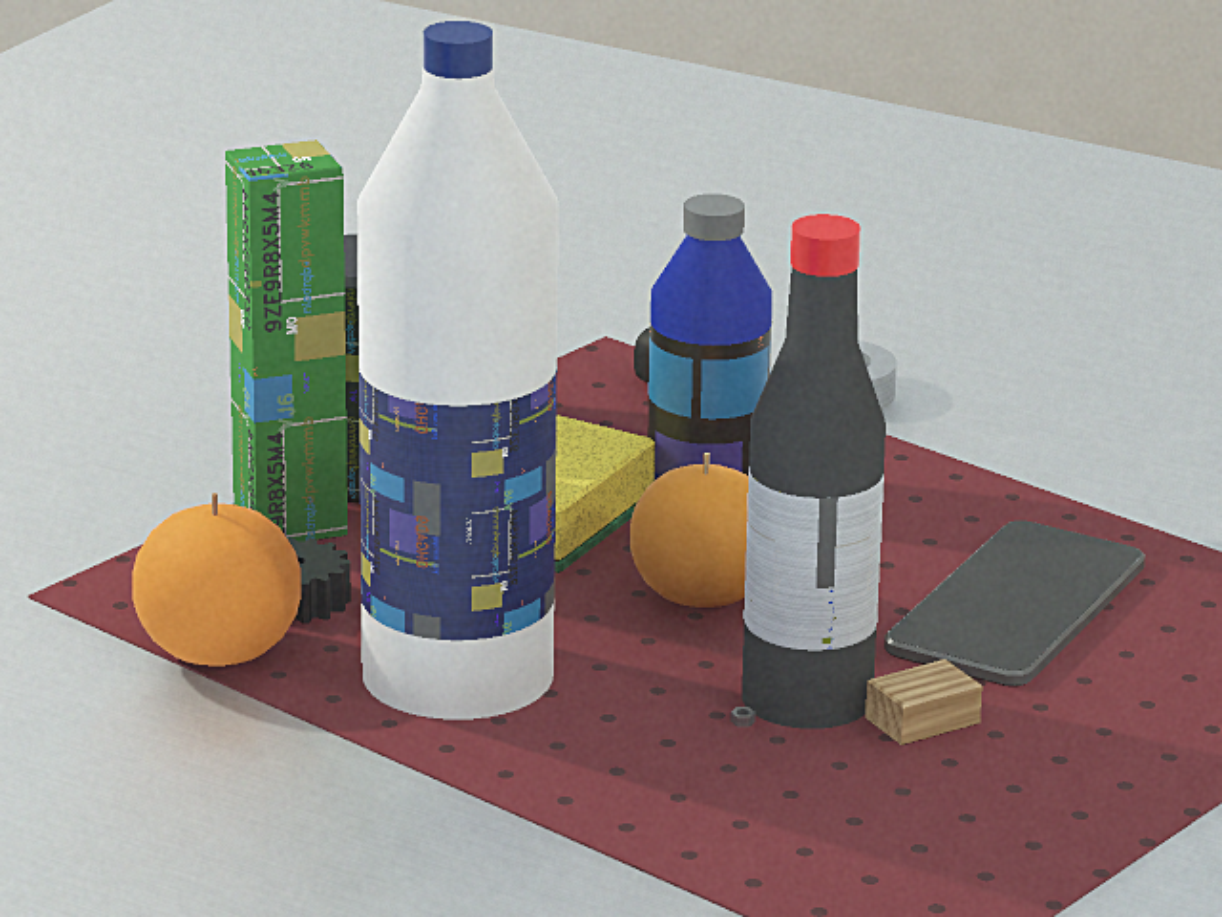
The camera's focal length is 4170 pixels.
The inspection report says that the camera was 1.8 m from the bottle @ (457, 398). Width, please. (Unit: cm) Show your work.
Depth ≈ 180.0 cm (your figure)
Edges: (359, 370), (556, 370)
Apparent size = 556 − 359 = 197 px
Real size = depth × apparent size / focal length = 180.0 × 197 / 4170 = 8.5 cm
